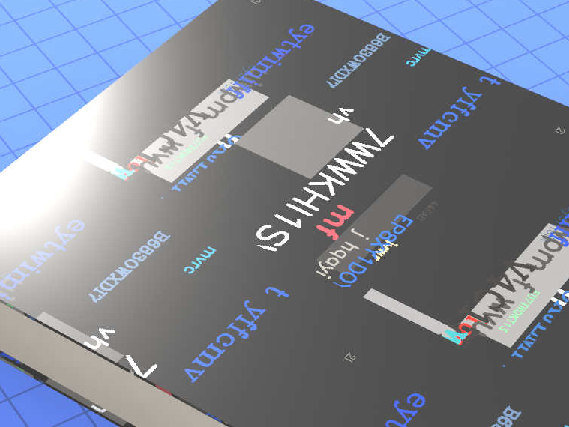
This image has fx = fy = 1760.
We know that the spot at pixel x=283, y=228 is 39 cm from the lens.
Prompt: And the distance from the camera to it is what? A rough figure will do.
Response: 39 cm

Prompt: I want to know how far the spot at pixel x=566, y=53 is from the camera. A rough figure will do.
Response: 47 cm

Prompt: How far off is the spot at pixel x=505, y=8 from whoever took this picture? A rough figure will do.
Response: 49 cm

